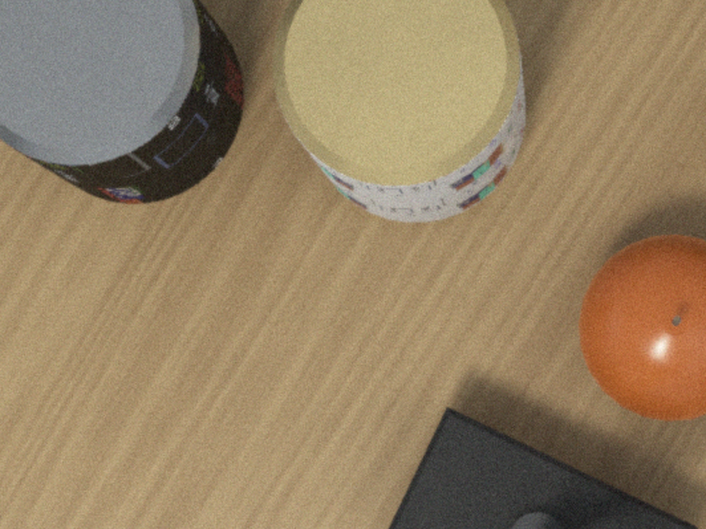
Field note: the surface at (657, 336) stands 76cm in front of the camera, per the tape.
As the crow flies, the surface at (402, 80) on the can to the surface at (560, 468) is 14.5cm.
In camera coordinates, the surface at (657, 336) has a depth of 76cm.
